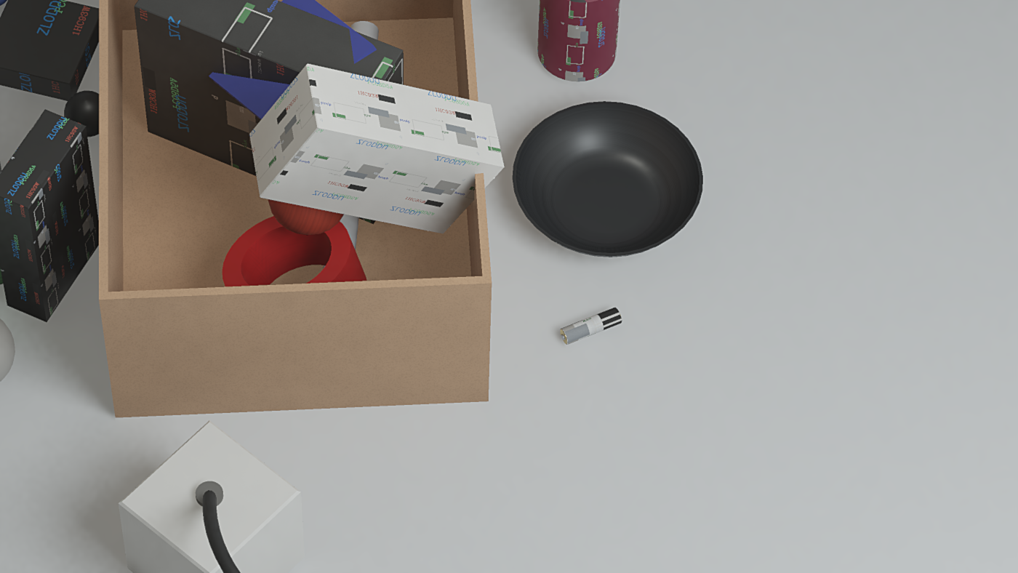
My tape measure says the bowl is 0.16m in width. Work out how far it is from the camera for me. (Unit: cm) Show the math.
Actual span = 16.0 cm (from the question)
Endpoints: (512, 179), (702, 179)
Apparent span = 702 - 512 = 190 px
Focal length ≈ 3470 px
Depth = focal length × actual span / apparent span = 3470 × 16.0 / 190 = 292.2 cm
